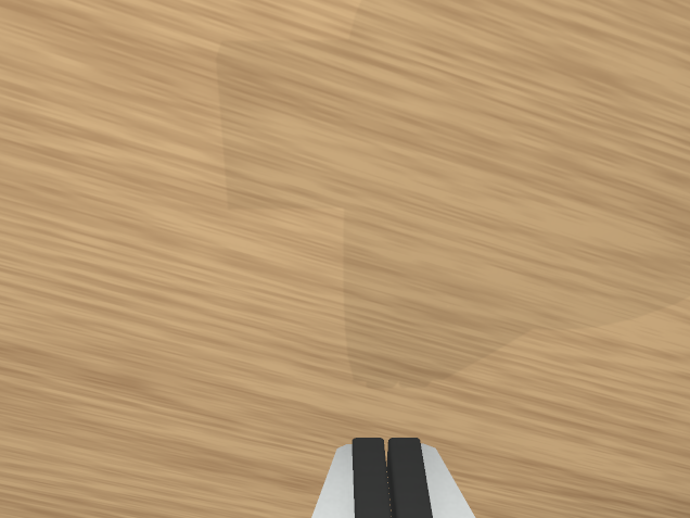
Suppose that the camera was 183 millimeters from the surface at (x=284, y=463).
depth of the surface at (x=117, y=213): 143 millimeters.
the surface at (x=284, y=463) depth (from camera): 183 millimeters.
